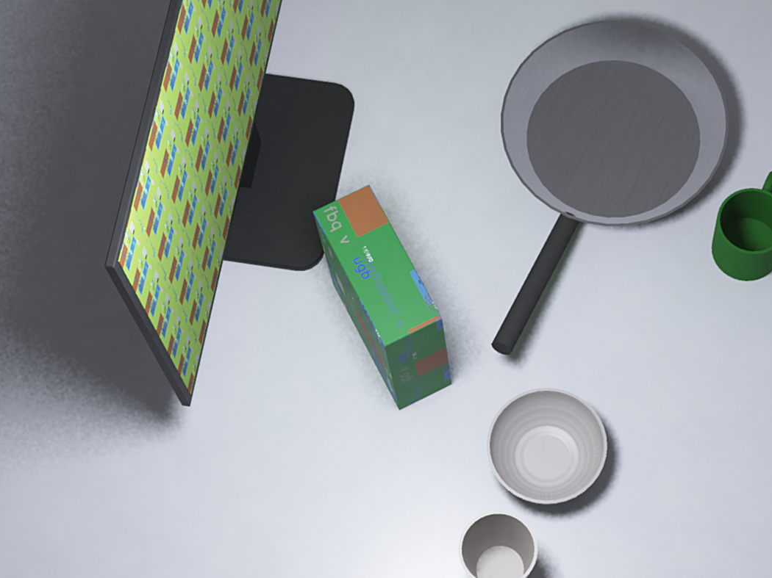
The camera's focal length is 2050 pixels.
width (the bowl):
0.4 feet
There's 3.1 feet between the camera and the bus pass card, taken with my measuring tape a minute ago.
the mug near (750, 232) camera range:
7.1 feet
